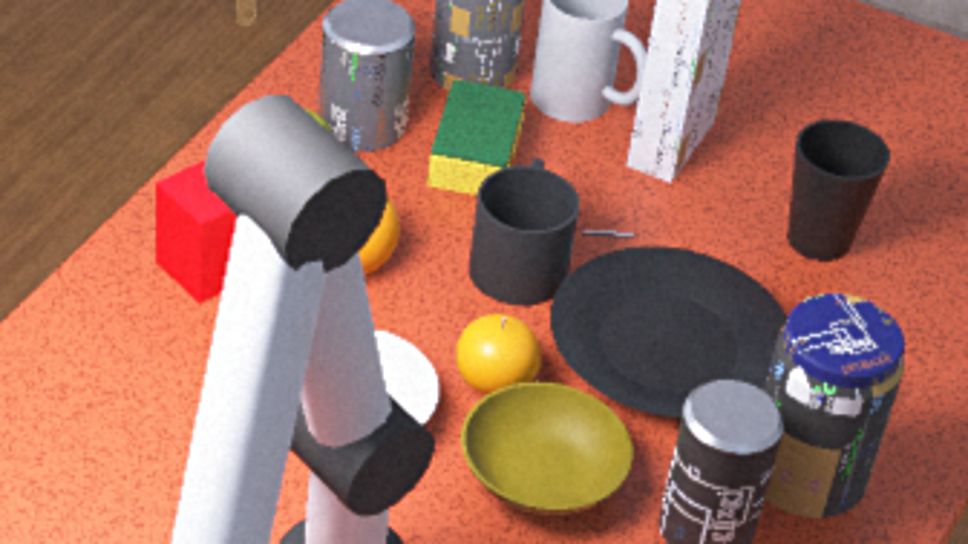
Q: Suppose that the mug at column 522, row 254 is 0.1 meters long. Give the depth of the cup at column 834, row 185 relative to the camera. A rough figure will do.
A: 1.5 meters
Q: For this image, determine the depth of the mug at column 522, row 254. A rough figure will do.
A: 1.5 meters
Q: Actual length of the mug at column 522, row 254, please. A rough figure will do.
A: 0.1 meters
